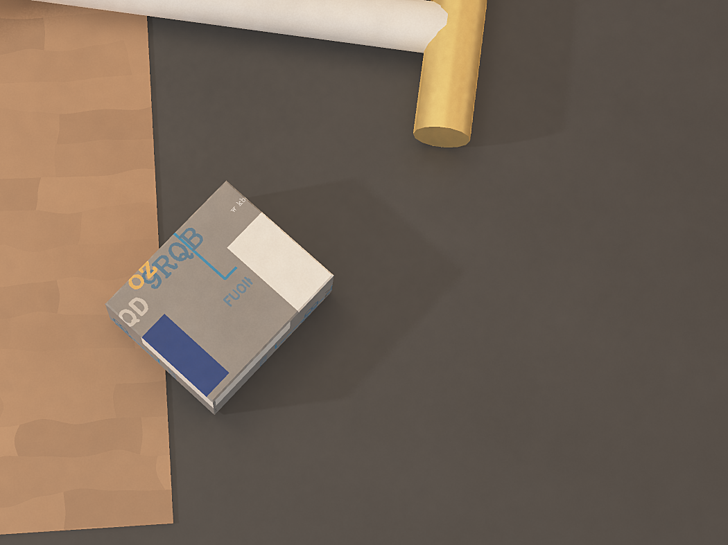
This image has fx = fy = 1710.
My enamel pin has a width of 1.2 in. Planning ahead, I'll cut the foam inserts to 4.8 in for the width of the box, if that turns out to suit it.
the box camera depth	30.3 in.
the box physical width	3.3 in.
